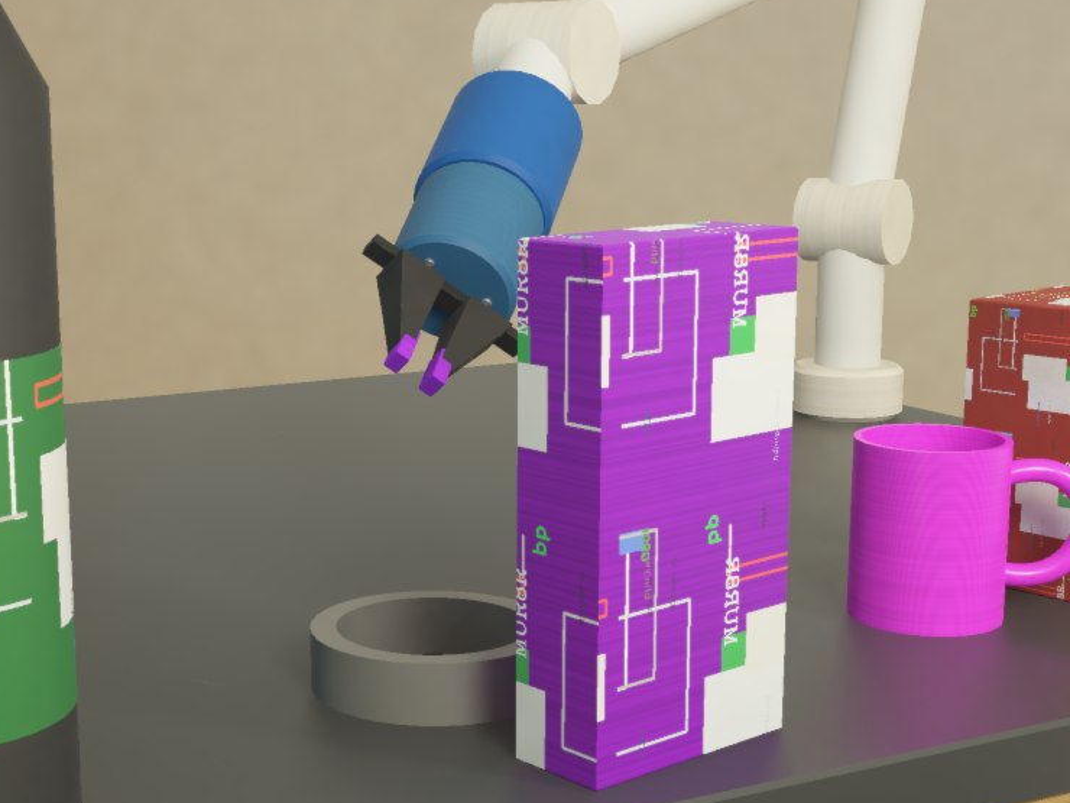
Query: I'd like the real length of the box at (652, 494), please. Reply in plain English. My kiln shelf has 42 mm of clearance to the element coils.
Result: Around 184 mm, longest side.
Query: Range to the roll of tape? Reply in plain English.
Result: 664 mm, roughly.
